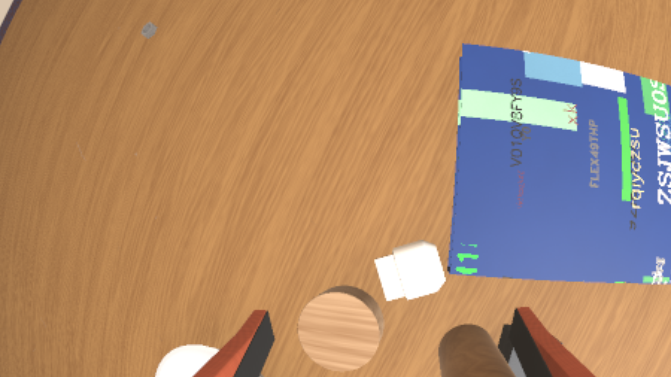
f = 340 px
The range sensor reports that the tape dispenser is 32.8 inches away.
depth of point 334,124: 8 inches.
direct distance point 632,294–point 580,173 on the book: 3.5 inches.
